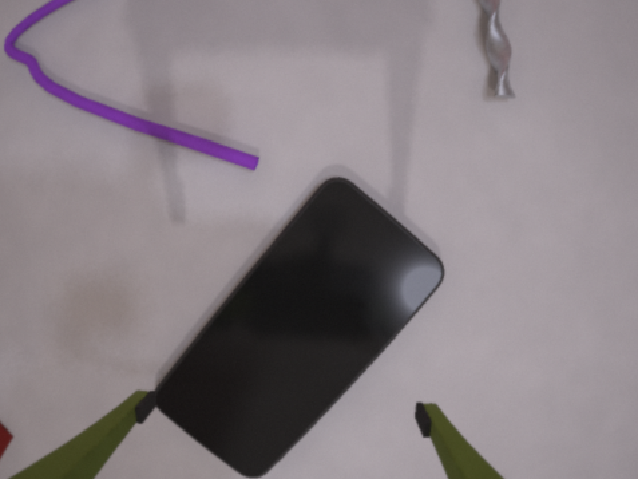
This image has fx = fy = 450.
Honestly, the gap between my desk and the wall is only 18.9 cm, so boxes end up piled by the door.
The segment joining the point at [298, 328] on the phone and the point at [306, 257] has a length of 3.1 cm.
